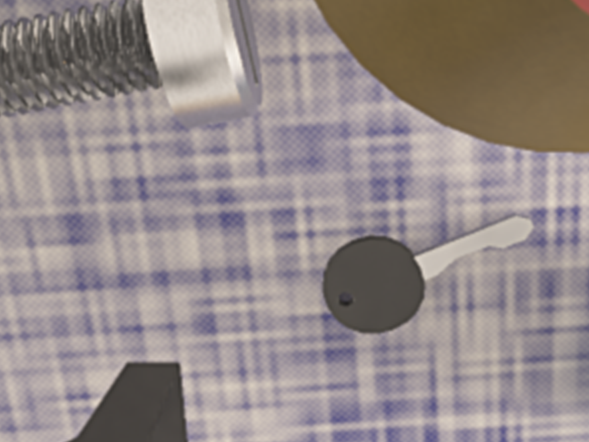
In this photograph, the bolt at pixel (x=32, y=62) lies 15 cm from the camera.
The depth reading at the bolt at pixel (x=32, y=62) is 15 cm.
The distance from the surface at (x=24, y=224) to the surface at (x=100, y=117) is 2.5 cm.
